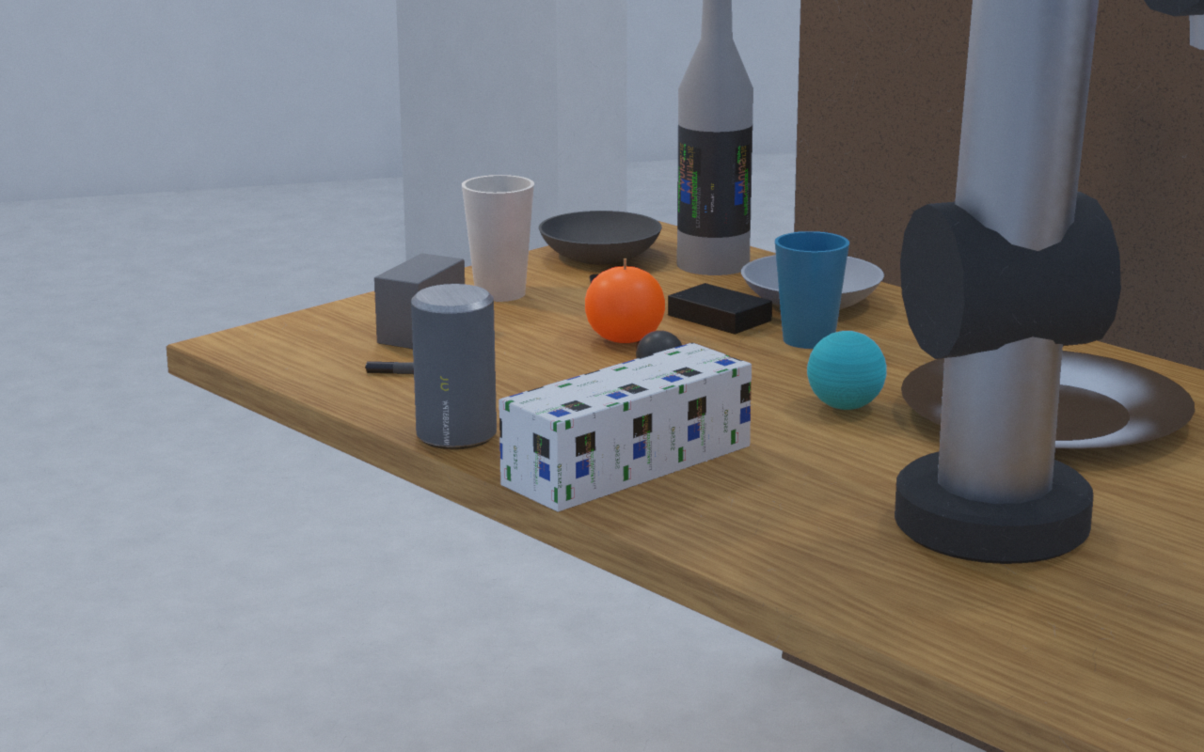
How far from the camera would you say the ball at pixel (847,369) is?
1.7 metres
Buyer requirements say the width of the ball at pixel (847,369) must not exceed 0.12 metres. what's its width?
0.07 metres
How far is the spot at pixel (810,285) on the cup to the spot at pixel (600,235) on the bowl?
0.4 metres
